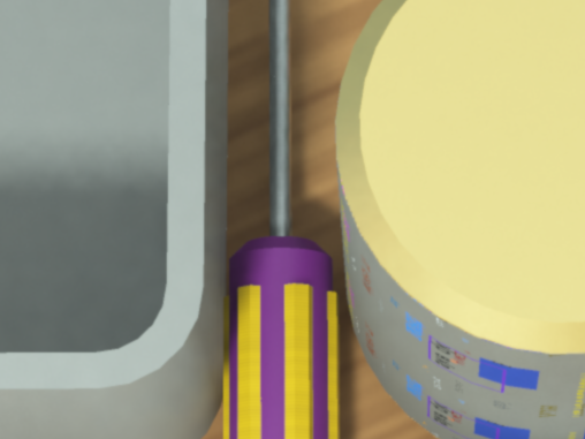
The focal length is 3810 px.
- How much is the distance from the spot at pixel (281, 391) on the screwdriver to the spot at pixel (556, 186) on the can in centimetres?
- 10.3 cm
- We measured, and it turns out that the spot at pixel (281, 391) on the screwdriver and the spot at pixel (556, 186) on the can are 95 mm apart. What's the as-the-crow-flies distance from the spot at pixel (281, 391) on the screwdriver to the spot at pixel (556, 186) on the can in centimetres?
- 9.5 cm
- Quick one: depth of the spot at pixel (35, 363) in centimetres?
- 59.5 cm
